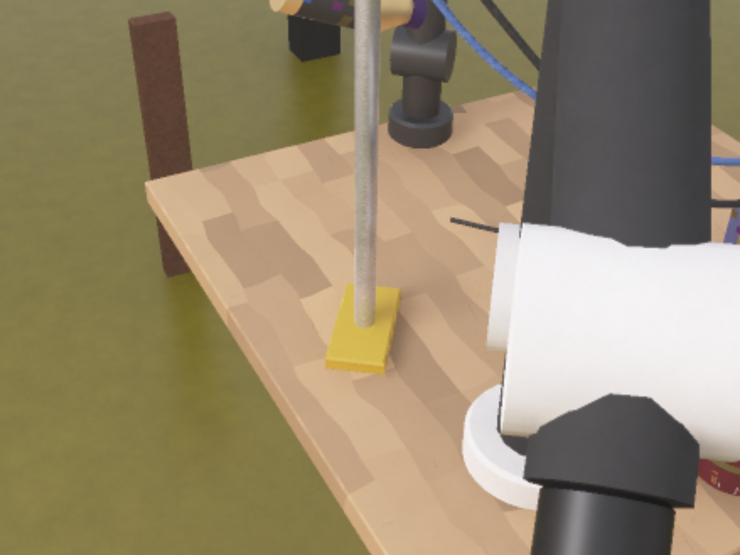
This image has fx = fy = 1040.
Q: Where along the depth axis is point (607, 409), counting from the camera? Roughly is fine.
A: The depth of point (607, 409) is 0.43m.
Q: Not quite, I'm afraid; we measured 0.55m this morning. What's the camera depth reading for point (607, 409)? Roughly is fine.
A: Point (607, 409) sits 0.55m from the camera.
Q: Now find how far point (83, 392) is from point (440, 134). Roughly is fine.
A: The distance from point (440, 134) to point (83, 392) is 1.42m.
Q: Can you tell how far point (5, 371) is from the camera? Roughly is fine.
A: Along the camera's viewing axis, point (5, 371) is 2.73m out.
